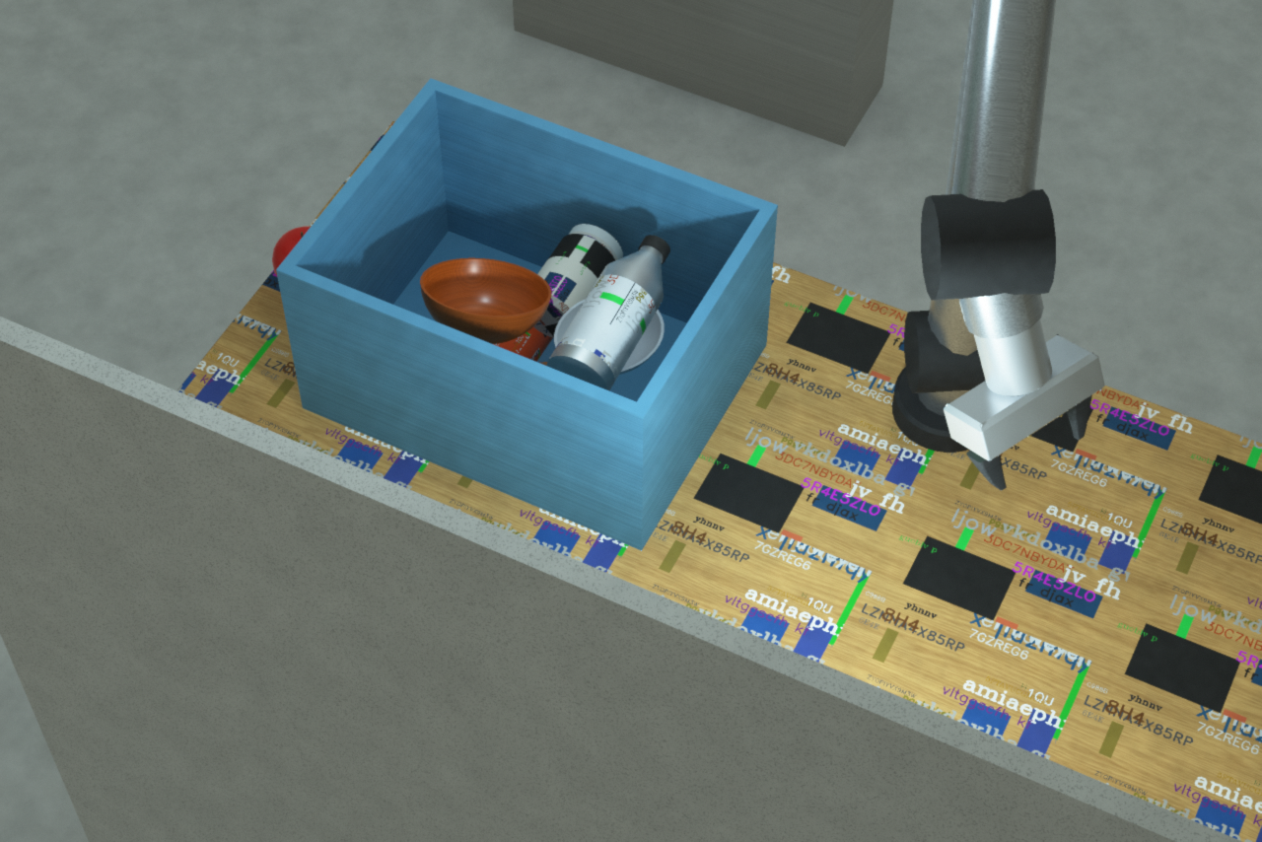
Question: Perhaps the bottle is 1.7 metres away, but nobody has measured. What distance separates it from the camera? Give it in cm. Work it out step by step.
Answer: True size: about 6.5 cm
Edge pixels: (589, 293), (646, 327)
Apparent size = sqrt((646 - 589)^2 + (327 - 293)^2) = 66 px
Focal length: about 2190 px
Distance from the camera = focal length * true size / apparent size = 2190 * 6.5 / 66 = 215.7 cm
